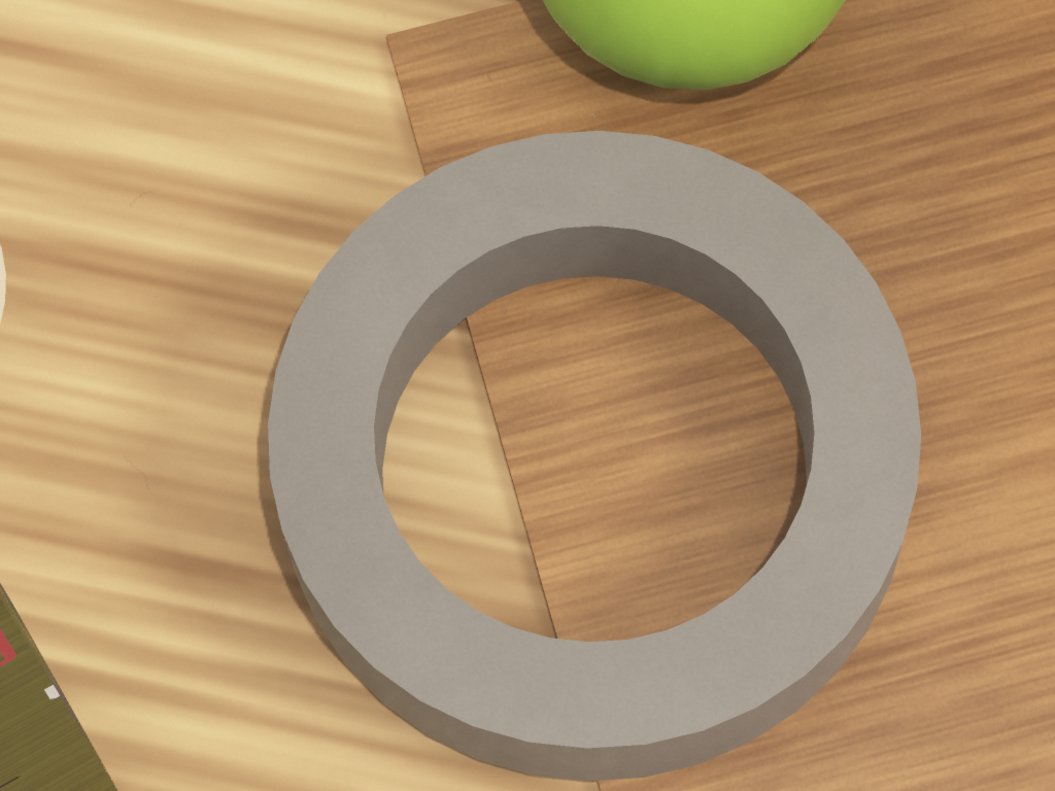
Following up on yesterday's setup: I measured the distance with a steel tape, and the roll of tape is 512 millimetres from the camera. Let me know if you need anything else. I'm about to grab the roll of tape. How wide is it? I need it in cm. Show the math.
Depth = 51.2 cm (from the question)
Edge pixels: (276, 368), (902, 539)
Size in pixels = sqrt((902 - 276)**2 + (539 - 368)**2) = 649 px
Focal length ~ 3330 px
Actual size = depth * size in pixels / focal length = 51.2 * 649 / 3330 = 10.0 cm
